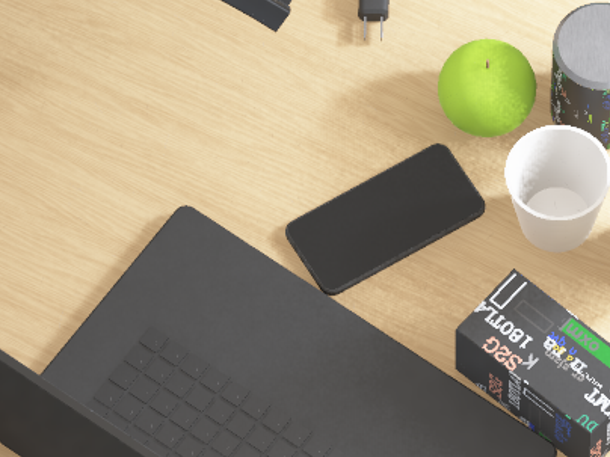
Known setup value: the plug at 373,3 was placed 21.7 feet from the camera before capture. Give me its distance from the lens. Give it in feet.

21.7 feet

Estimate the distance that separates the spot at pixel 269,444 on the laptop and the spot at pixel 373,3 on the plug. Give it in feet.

1.5 feet

